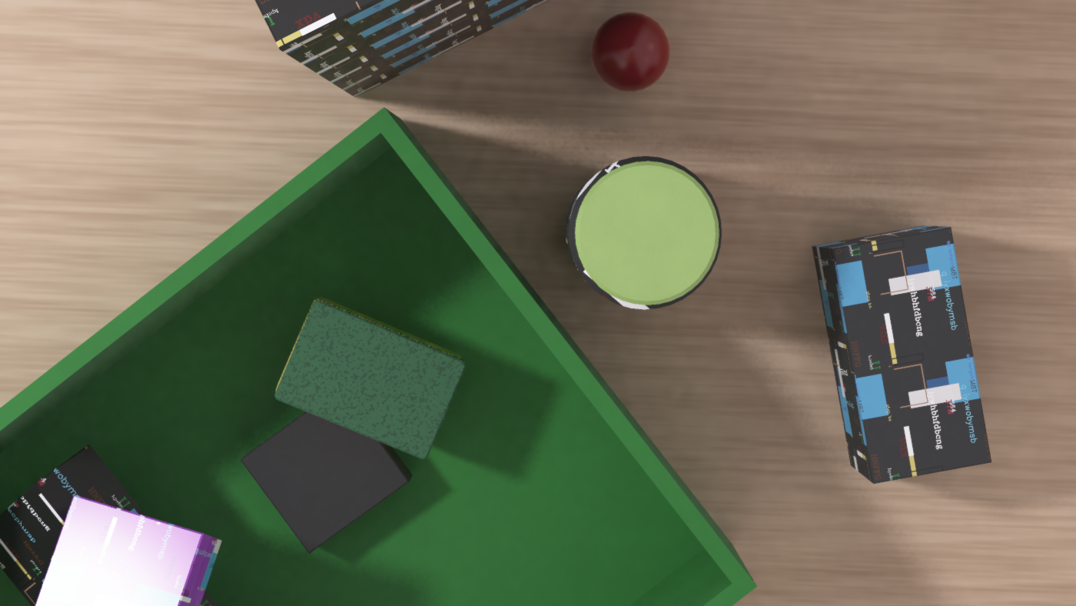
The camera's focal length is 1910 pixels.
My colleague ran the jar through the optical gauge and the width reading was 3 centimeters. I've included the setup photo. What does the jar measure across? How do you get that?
Actual size ≈ 3.0 cm (from the question)
Answer: 3.0 cm
